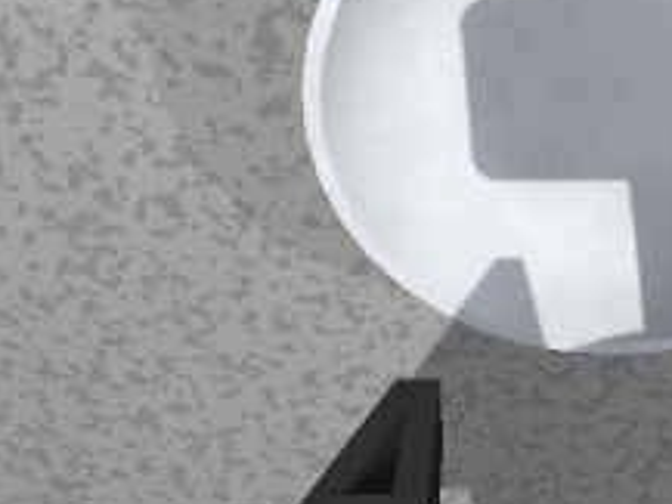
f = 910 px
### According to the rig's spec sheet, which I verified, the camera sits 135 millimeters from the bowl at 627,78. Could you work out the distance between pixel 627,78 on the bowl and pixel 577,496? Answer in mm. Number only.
112

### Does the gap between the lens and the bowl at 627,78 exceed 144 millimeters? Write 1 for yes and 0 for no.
0

